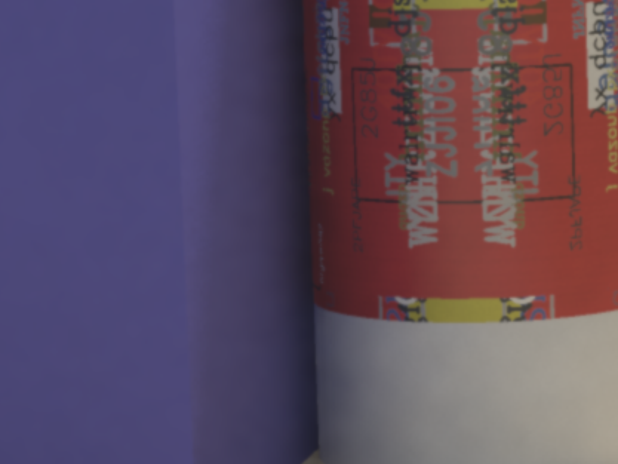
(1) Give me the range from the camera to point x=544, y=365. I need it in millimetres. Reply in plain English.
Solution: 780 mm.
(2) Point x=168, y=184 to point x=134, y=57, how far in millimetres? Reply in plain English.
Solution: ~29 mm
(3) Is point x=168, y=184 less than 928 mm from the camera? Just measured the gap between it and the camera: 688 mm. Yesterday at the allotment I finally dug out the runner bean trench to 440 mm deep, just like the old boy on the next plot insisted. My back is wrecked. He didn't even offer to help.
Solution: Yes.
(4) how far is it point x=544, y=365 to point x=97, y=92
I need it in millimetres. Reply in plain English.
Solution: It comes to 135 mm.
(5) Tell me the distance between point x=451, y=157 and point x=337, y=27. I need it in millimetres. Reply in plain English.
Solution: Straight line: 42 mm.
